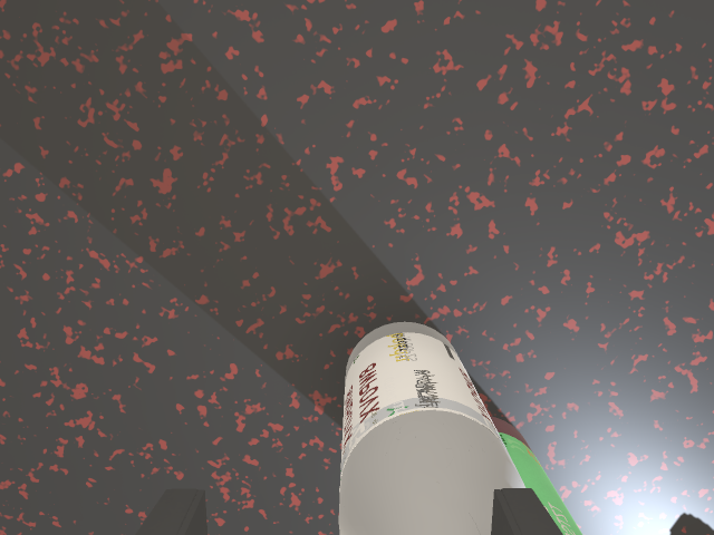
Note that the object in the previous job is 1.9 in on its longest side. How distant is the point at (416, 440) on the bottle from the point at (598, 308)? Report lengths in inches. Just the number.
5.5
